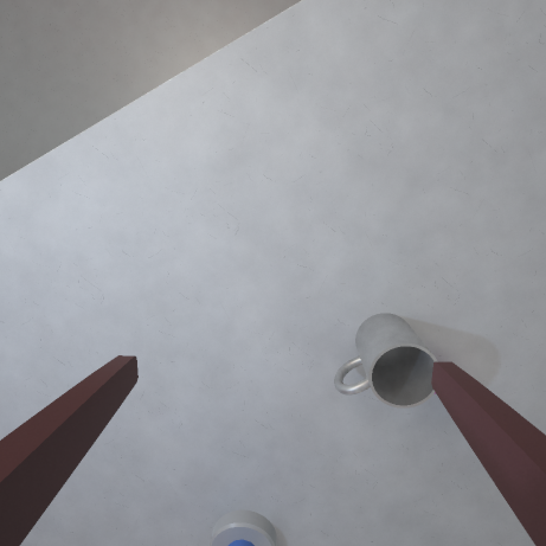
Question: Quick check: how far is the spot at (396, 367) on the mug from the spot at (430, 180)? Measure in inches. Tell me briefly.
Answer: 8.6in or so.

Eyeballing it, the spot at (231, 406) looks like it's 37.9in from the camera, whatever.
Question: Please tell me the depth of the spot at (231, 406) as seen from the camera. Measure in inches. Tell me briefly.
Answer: Approximately 16.7in.

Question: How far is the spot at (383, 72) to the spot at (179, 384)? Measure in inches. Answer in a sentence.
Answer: It's about 17in.

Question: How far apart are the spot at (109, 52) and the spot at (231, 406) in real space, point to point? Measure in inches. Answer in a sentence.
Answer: My estimate is 48.5in.

